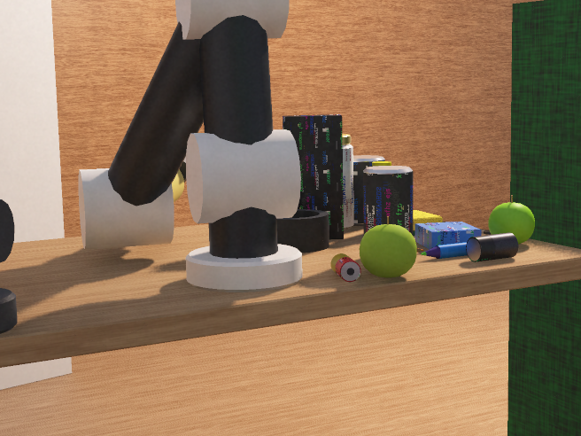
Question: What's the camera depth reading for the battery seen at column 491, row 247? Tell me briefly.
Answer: I'd say 49.9 inches.

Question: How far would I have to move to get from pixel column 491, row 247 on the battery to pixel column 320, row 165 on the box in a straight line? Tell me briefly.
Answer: approx 12.2 inches

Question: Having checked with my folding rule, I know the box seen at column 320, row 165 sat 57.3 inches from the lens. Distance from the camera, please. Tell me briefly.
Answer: It's 57.3 inches away.

